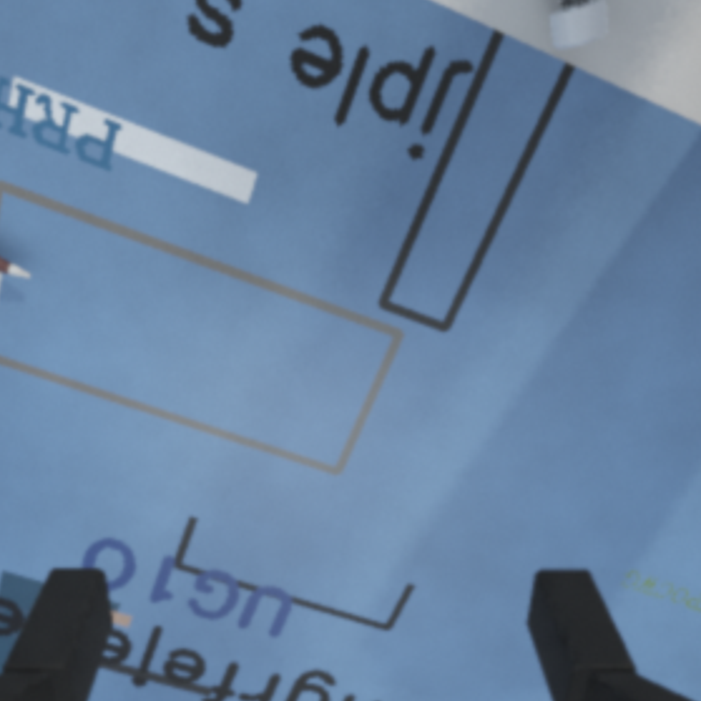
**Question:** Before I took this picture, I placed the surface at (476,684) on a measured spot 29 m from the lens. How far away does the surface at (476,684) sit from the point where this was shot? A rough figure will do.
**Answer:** About 29 centimetres, going by the photo. Is 29 m a typo?

